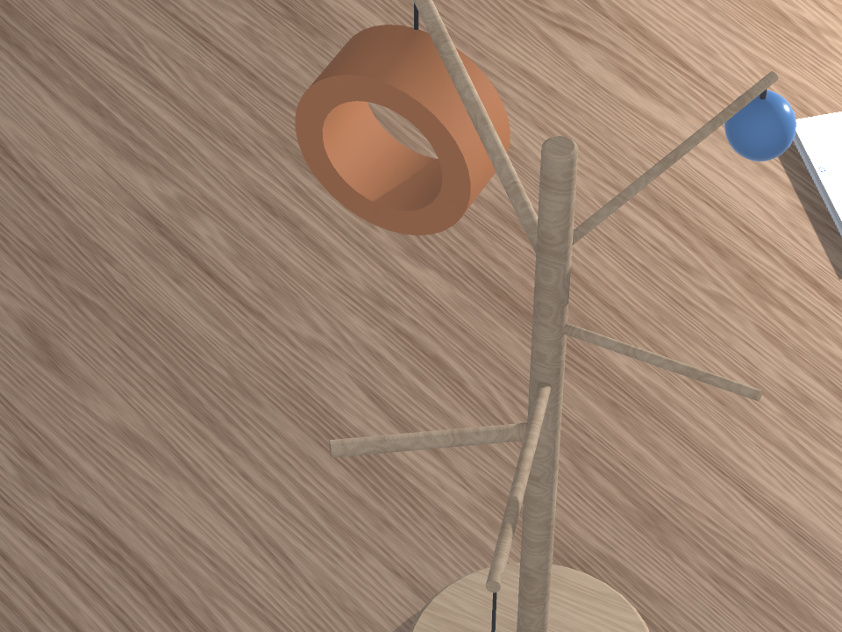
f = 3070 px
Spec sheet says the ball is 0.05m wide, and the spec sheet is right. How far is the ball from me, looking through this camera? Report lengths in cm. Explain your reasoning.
Physical size ≈ 5.0 cm (from the question)
Edge pixels: (736, 151), (790, 108)
Size in pixels = √((790 - 736)² + (151 - 108)²) = 69 px
Distance from the camera = focal length · physical size / size in pixels = 3070 · 5.0 / 69 = 222.5 cm
